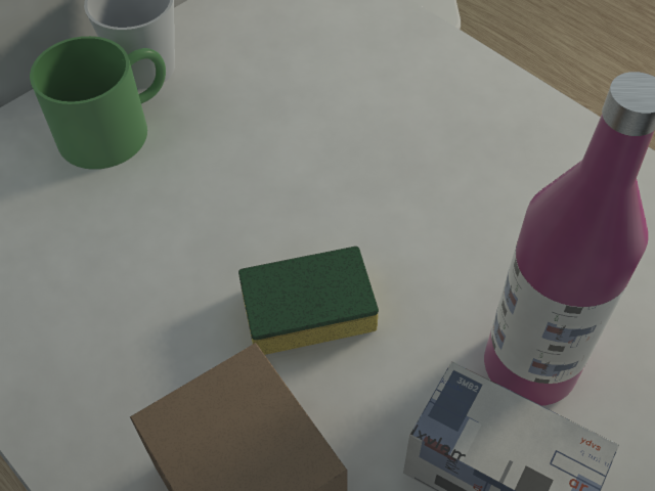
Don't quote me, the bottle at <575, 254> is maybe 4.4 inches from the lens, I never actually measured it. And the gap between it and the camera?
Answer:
~19.5 inches.
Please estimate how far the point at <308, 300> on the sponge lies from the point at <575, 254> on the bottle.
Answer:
~9.6 inches.
